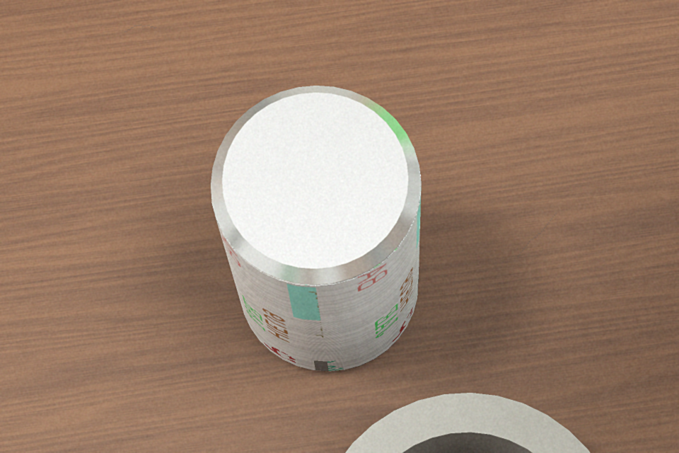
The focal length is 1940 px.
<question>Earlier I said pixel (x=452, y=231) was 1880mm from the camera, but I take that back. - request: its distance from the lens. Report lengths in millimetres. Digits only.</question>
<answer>726</answer>
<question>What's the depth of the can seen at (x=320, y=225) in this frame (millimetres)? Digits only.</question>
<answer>600</answer>
